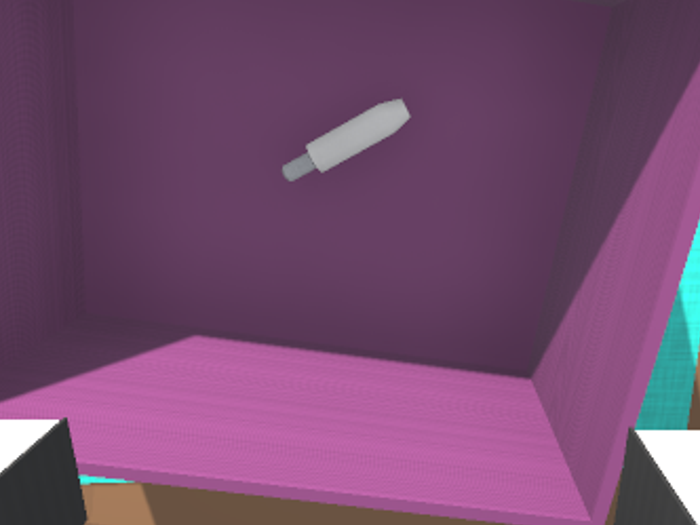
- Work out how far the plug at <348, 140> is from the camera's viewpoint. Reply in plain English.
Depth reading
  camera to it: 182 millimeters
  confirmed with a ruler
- Seen from the camera, the plug at <348, 140> lies at a depth of 182 millimeters.
